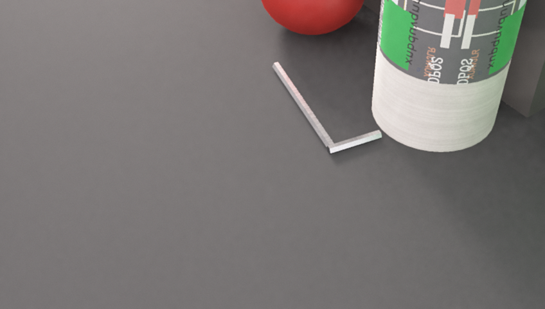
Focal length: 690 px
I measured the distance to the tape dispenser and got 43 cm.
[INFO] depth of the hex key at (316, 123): 33 cm
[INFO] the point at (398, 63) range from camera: 30 cm
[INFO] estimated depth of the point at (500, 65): 29 cm
